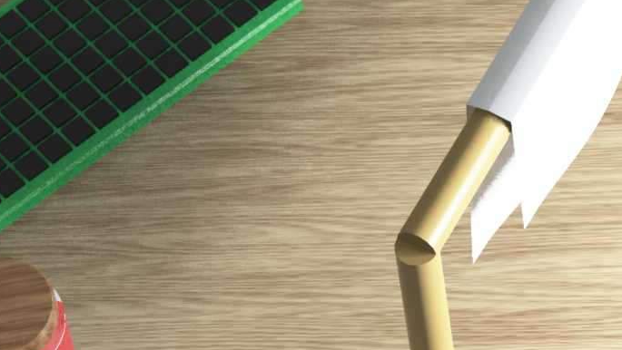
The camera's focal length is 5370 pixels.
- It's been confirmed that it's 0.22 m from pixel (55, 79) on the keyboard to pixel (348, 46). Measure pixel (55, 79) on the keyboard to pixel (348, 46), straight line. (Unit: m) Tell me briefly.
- From what you told me, 0.22 m.
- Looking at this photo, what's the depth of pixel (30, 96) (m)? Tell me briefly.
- Depth: 4 m.
